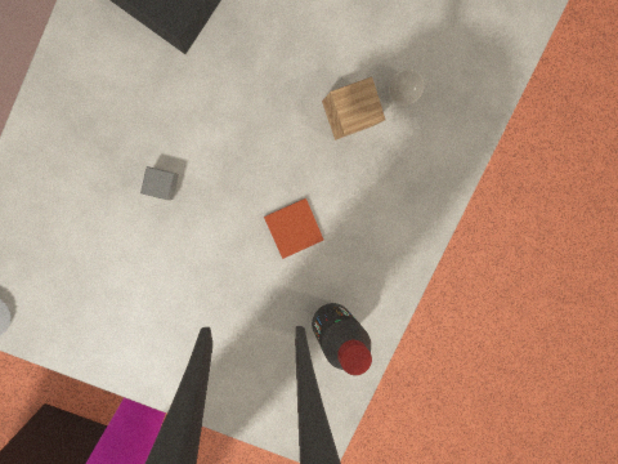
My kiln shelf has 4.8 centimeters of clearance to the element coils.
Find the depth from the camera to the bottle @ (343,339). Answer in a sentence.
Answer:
The bottle @ (343,339) is at a depth of 38.2 centimeters.
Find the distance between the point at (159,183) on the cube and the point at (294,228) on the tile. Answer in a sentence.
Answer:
Between the point at (159,183) on the cube and the point at (294,228) on the tile, the distance is 15.4 centimeters.
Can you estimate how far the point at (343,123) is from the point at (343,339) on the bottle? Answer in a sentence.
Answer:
Measured in 3D, the distance from the point at (343,339) on the bottle to the point at (343,123) is 21.7 centimeters.
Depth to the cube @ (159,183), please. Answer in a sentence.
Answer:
Measured from the camera, the cube @ (159,183) is 39 centimeters away.
